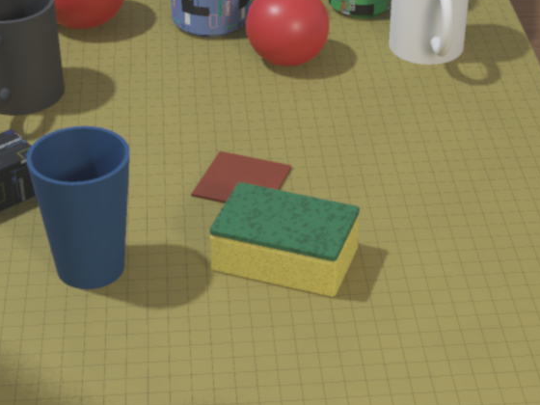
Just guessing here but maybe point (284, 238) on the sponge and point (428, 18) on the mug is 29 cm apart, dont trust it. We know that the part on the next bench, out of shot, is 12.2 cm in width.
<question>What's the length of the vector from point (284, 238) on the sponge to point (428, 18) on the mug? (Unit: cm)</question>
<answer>The direct distance between point (284, 238) on the sponge and point (428, 18) on the mug works out to 31.8 centimetres.</answer>
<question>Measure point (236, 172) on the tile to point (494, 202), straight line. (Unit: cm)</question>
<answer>Point (236, 172) on the tile and point (494, 202) are 19.8 centimetres apart.</answer>
